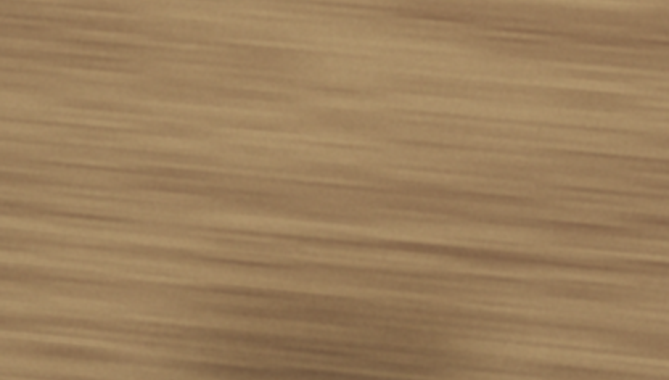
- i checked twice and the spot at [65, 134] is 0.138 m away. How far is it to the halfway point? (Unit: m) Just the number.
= 0.069
